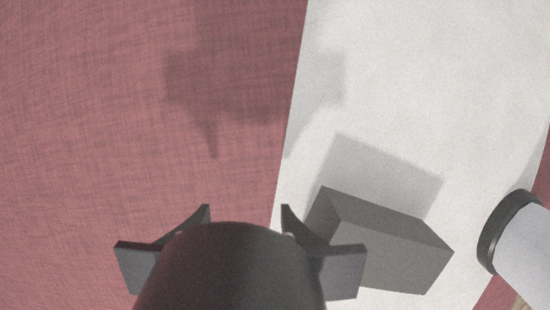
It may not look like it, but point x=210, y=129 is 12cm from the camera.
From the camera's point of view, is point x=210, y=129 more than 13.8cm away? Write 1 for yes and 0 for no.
0

